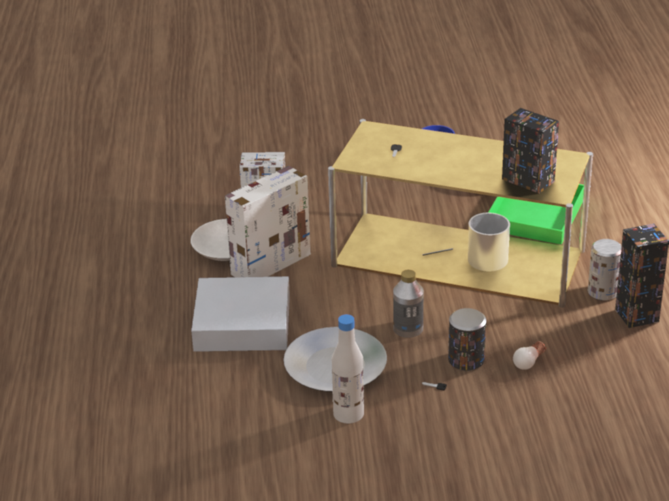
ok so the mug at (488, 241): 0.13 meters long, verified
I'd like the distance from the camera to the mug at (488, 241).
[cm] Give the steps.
Real size = 13.0 cm (from the question)
Opposite edges: (487, 271), (489, 213)
Size in pixels = √((489 − 487)² + (271 − 213)²) = 58 px
Focal length ≈ 1480 px
Distance = focal length × real size / size in pixels = 1480 × 13.0 / 58 = 331.7 cm
